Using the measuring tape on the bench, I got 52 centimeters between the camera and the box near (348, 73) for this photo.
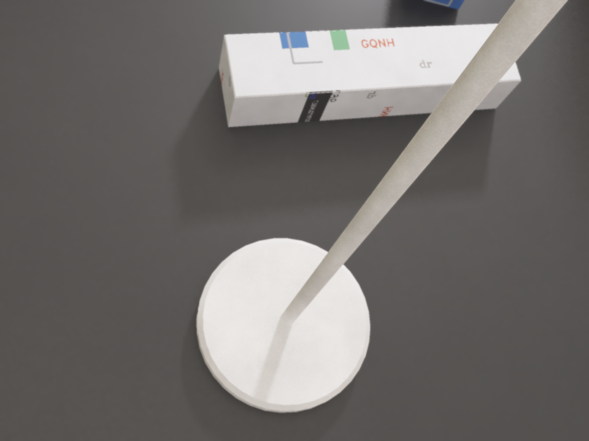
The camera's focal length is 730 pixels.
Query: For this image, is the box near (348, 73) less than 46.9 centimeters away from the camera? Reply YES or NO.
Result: NO.
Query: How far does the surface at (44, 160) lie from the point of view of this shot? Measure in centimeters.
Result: 50.2 centimeters.
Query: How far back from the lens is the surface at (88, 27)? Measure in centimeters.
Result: 54.4 centimeters.
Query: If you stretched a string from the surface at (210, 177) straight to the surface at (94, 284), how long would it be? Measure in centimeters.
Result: 11.1 centimeters.
